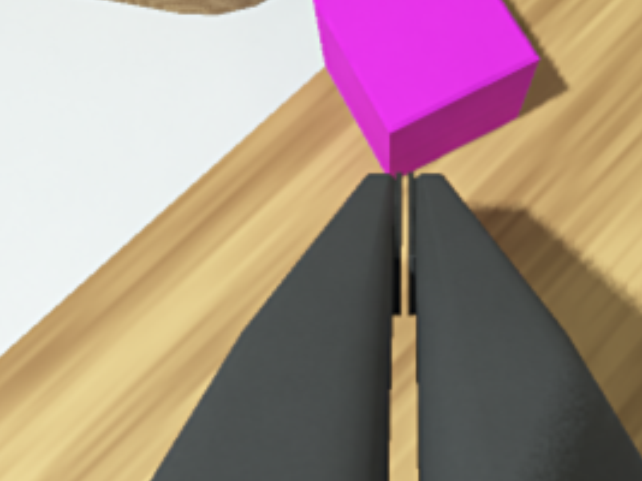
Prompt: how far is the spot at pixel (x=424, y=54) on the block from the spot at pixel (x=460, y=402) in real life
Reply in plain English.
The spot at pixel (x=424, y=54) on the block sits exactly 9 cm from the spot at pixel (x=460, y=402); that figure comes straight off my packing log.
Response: 9 cm, going by the figure you gave.

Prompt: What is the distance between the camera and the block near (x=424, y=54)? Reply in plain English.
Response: It's 14.4 cm away.

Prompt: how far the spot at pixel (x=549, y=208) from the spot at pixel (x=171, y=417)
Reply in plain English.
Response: I get 8.5 cm.

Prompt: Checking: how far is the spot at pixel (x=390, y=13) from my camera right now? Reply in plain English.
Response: That's 14.7 cm.

